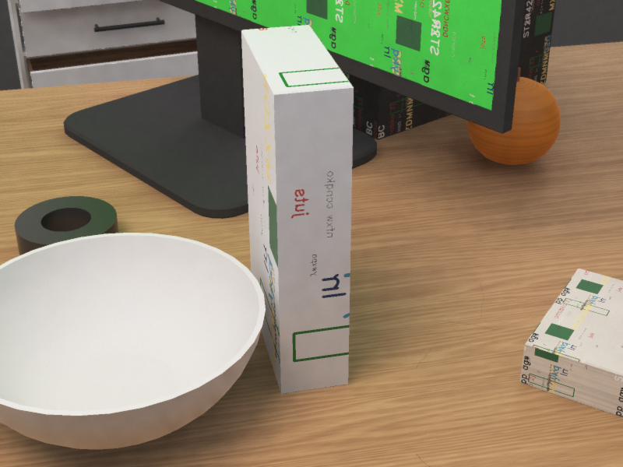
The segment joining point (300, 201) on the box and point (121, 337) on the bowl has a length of 153 millimetres.
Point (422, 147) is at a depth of 787 millimetres.
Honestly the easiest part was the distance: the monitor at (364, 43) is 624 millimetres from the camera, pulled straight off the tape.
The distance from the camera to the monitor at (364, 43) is 624 millimetres.
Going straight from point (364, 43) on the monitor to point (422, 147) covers 180 millimetres.
